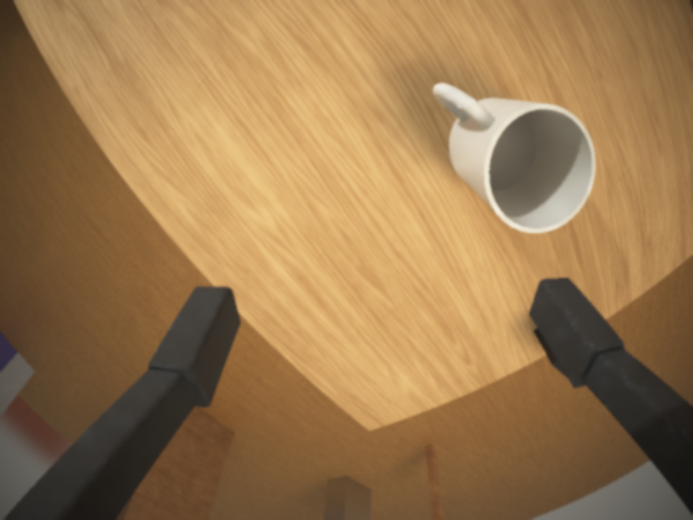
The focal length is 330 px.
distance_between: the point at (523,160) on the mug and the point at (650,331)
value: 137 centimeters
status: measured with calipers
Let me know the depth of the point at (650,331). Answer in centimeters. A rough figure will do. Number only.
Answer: 90
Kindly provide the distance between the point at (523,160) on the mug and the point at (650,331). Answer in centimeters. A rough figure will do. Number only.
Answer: 137
